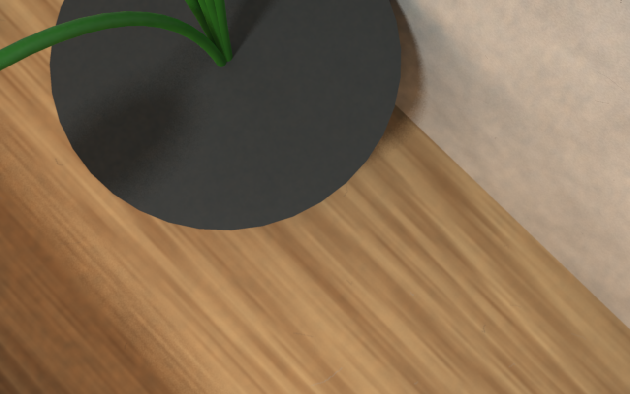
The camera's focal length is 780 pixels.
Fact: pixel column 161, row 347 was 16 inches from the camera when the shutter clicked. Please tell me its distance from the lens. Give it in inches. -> 16
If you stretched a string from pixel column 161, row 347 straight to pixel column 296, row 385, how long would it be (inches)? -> 2.9
